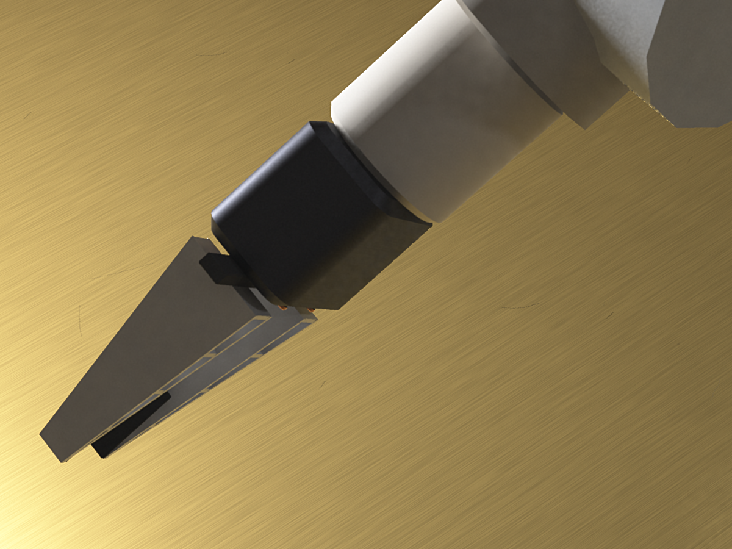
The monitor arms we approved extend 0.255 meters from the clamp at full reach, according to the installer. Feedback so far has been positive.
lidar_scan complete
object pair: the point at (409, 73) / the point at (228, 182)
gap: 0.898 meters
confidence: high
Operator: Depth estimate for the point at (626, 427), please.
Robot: The depth is 1.764 meters.
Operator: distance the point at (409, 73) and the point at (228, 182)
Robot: It comes to 0.898 meters.
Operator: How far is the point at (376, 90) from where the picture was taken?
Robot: Depth: 1.082 meters.
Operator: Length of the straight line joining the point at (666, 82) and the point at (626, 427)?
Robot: I get 0.768 meters.
